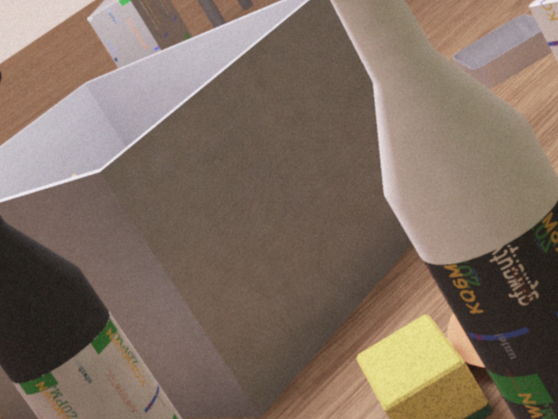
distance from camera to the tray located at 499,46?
1.359 meters.
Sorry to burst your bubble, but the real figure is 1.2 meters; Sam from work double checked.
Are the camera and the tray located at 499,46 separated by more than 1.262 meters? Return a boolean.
False
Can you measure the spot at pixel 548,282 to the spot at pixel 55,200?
0.386 meters.
